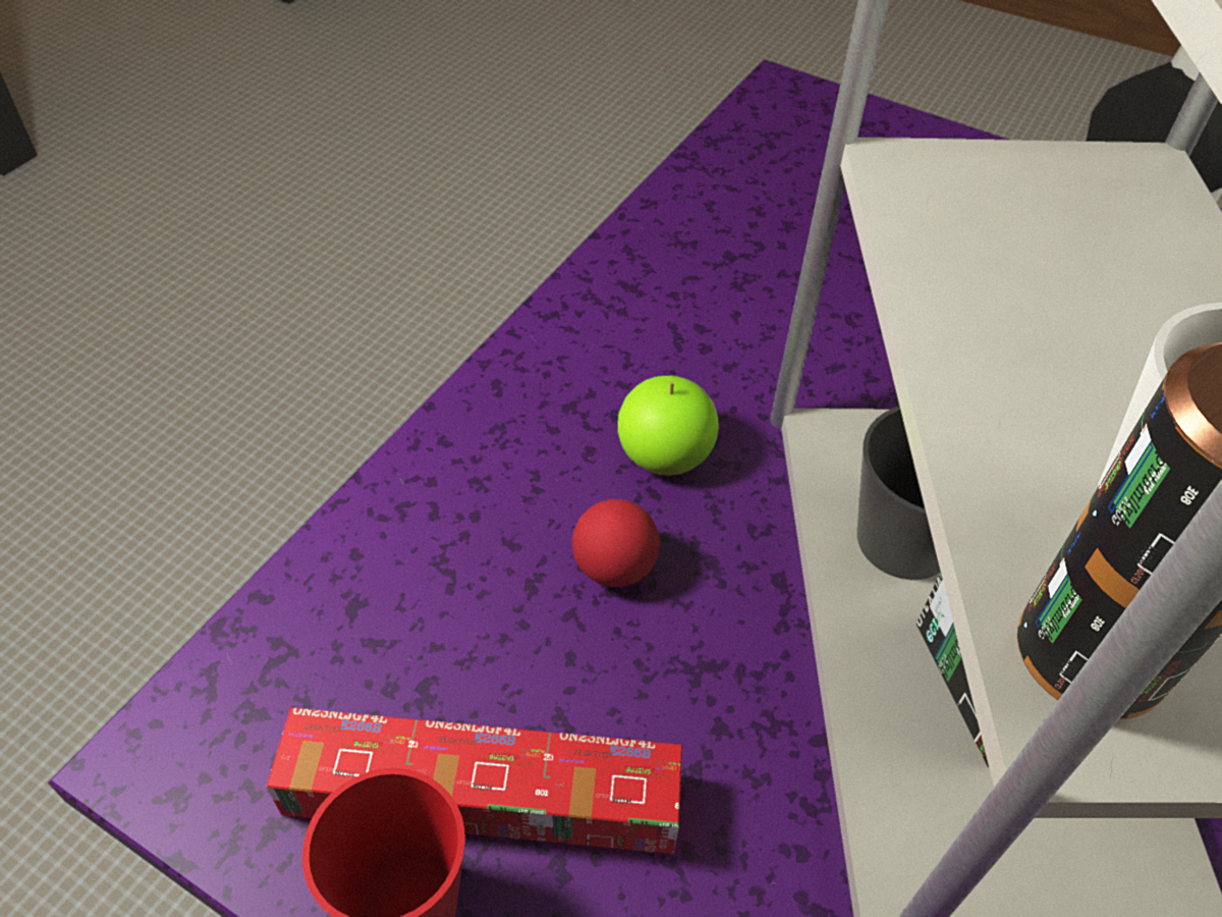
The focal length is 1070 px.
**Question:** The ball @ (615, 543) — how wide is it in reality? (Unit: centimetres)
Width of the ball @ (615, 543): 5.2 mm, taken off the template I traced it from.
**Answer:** Roughly 5.2 centimetres. The 5.2 mm figure must have the wrong number or unit.

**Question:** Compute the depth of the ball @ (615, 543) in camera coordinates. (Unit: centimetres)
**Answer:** Around 63.6 centimetres.

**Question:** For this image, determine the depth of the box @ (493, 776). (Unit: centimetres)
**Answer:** The camera is 55.3 centimetres from the box @ (493, 776).

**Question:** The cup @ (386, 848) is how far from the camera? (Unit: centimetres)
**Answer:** Approximately 54.5 centimetres.

